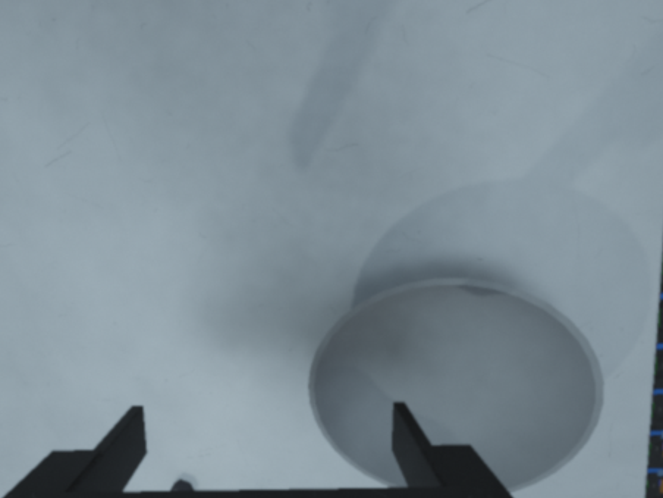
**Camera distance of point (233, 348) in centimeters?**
about 19.8 cm

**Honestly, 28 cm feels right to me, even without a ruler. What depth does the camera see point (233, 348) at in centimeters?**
about 19.8 cm

